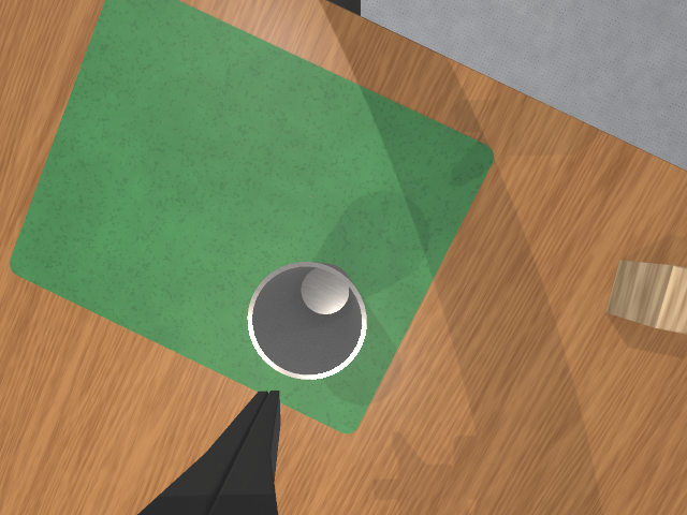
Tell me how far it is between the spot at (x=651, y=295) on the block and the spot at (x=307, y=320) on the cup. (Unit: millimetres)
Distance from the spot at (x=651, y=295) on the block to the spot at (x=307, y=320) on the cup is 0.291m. 291
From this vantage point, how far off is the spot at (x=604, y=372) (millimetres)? 299
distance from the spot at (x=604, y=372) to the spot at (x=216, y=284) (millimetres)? 396
